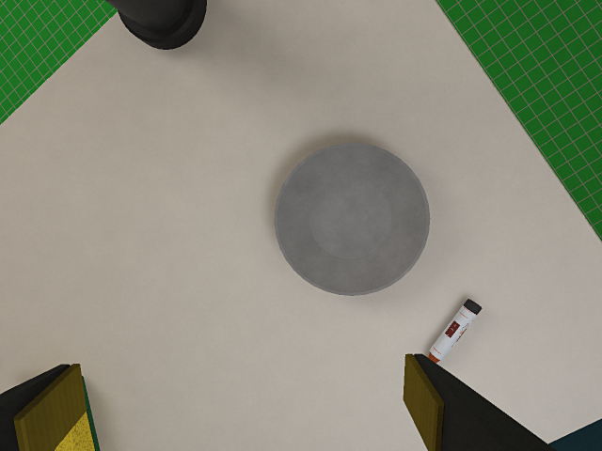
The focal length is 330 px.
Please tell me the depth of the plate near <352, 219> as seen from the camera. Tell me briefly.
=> Depth: 34.1 cm.
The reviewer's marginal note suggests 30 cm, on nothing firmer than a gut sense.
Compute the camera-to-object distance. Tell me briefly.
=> The depth is 34.1 cm.
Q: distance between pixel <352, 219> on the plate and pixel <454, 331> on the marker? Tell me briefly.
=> About 15.1 cm, straight-line.
